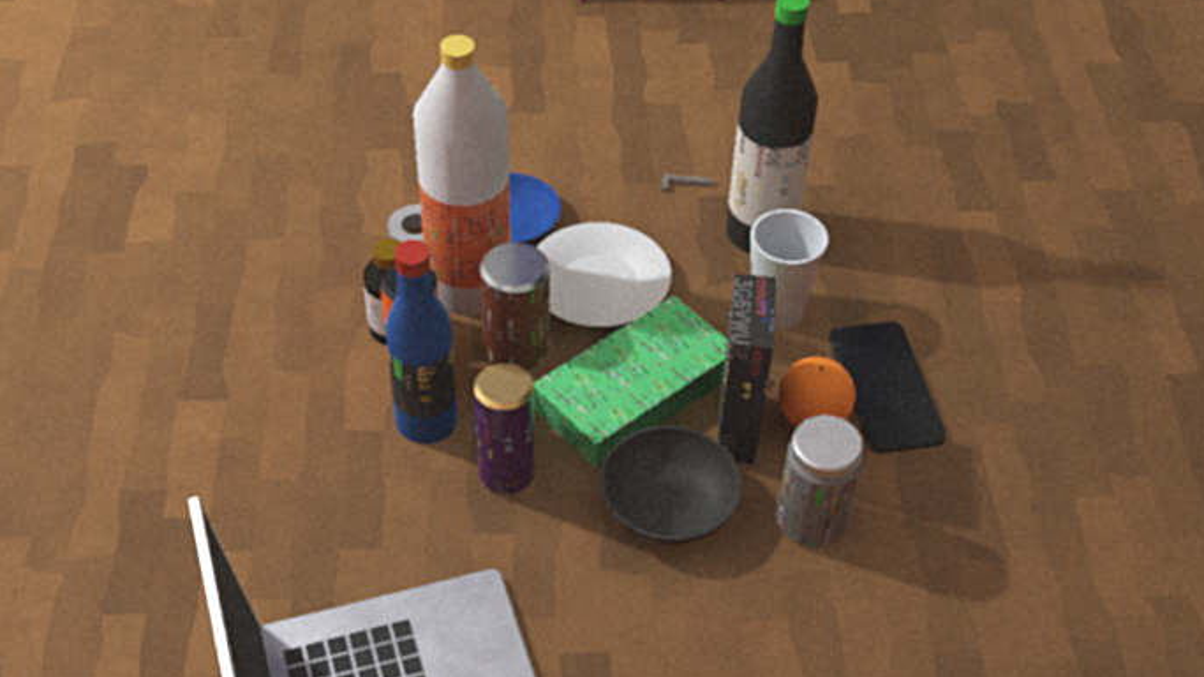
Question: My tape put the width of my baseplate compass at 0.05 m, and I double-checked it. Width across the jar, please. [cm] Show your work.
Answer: Depth ≈ 144.6 cm
Opposite edges: (785, 474), (856, 488)
Span in the image = √((856 − 785)² + (488 − 474)²) = 72 px
Focal length ≈ 1660 px
Actual span = depth × span in the image / focal length = 144.6 × 72 / 1660 = 6.3 cm
